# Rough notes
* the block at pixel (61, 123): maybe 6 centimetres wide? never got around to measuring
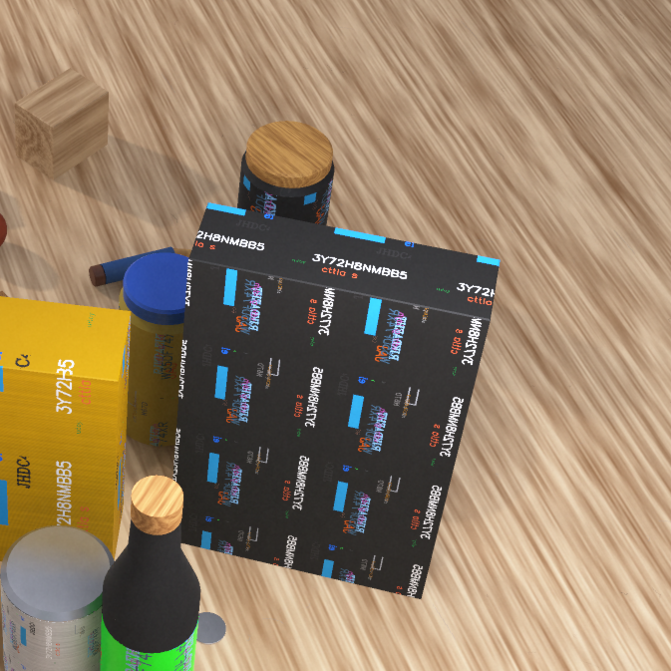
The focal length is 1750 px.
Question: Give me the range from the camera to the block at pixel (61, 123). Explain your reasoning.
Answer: True size ~ 9.9 cm
Edge pixels: (16, 153), (108, 91)
Size in the image = sqrt((108 - 16)**2 + (153 - 91)**2) = 111 px
Distance from the camera = focal length * true size / size in the image = 1750 * 9.9 / 111 = 156.1 cm
